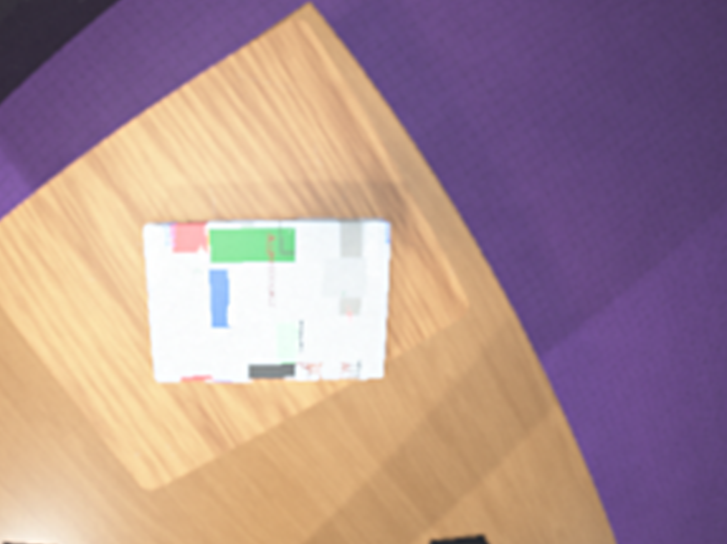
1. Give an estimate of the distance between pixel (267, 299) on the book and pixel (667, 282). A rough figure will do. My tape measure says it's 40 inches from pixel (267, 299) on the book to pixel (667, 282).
The 3D distance between pixel (267, 299) on the book and pixel (667, 282) comes to 40 inches.
